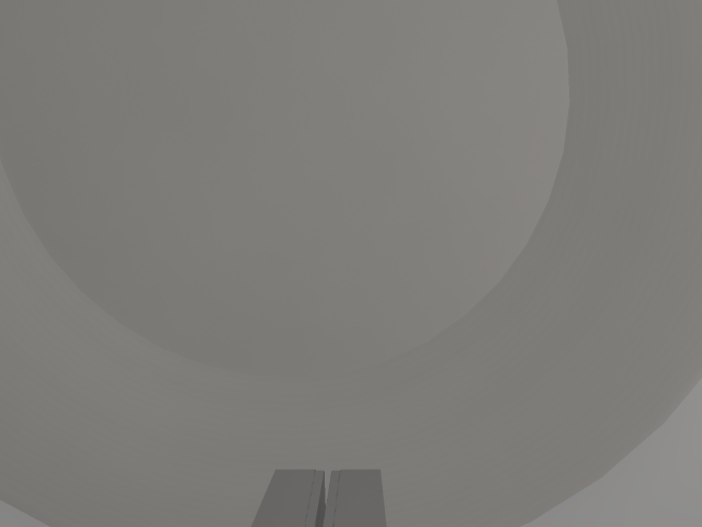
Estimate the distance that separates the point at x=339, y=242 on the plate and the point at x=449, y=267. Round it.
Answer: 3 cm
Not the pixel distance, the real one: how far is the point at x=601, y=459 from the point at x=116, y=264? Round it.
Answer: 14 cm
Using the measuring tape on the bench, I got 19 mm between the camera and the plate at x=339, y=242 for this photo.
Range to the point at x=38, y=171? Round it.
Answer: 19 cm
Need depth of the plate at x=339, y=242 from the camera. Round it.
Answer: About 19 cm, going by the photo. Is 19 mm a typo?
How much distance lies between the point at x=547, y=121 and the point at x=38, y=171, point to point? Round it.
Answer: 13 cm
